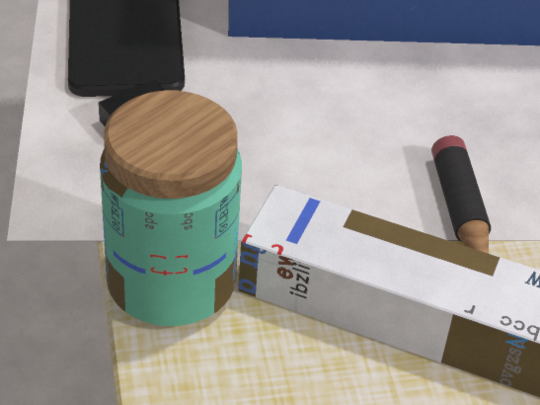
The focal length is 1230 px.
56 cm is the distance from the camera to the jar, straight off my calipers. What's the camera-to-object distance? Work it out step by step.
Depth = 56.0 cm (your figure)
There's nothing to calculate: the depth is 56.0 cm.
